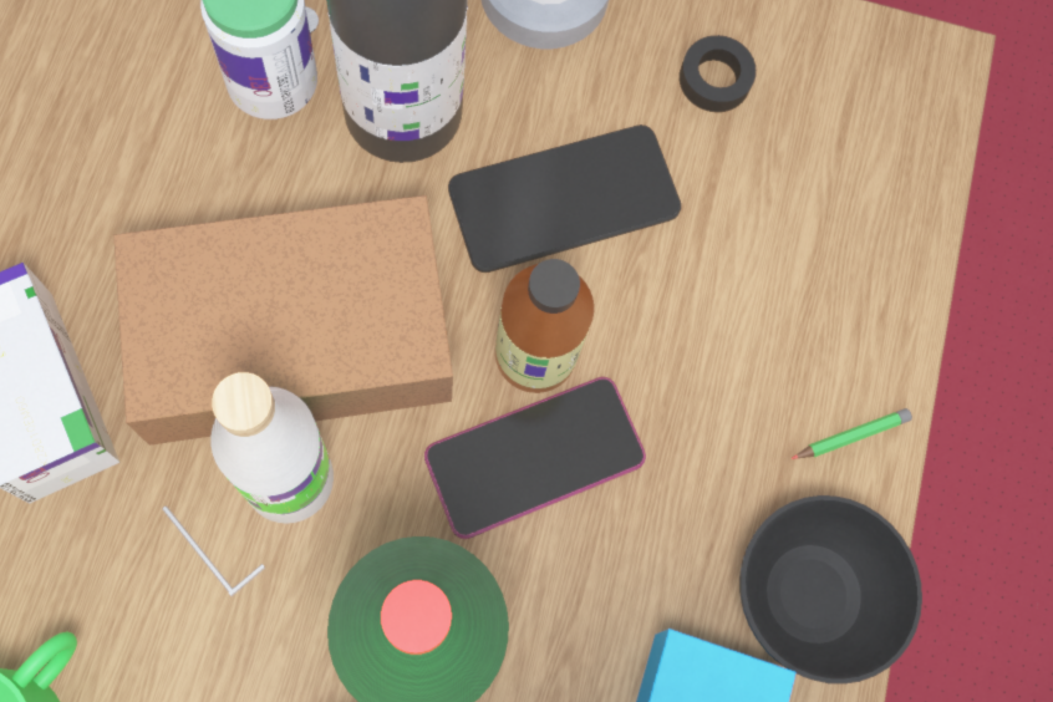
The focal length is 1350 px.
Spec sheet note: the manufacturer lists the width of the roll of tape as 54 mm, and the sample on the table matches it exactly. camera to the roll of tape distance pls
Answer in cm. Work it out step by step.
True span: about 5.4 cm, as given
Opposite edges: (685, 57), (749, 90)
Span in pixels = sqrt((749 - 685)^2 + (90 - 57)^2) = 72 px
Distance from the camera = focal length * true span / span in pixels = 1350 * 5.4 / 72 = 101.3 cm
